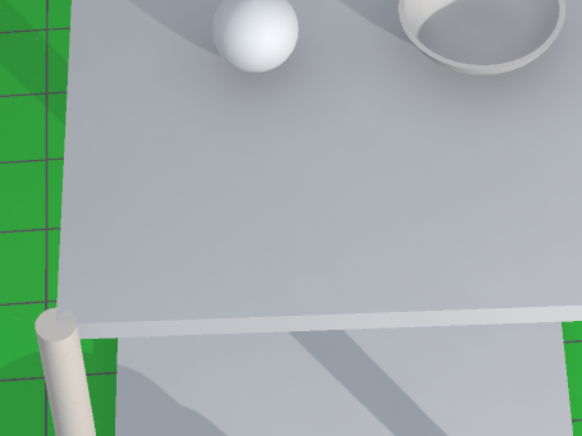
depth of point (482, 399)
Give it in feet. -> 4.9
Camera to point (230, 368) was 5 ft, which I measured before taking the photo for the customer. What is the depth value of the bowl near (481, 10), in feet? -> 4.3
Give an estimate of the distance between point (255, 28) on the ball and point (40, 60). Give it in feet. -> 1.5
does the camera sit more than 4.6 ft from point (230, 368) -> yep
